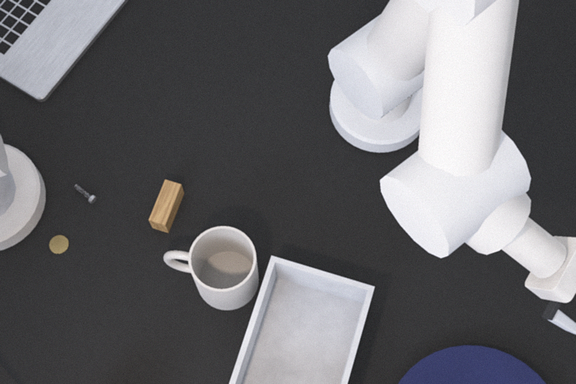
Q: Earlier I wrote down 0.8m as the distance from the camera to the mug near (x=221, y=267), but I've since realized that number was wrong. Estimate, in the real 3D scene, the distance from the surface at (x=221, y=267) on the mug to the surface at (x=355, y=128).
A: ~0.255m
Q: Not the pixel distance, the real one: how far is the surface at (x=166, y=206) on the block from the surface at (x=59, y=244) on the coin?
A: ~0.151m
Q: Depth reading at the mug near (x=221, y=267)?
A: ~1.079m
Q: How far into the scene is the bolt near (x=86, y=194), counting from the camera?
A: ~1.109m
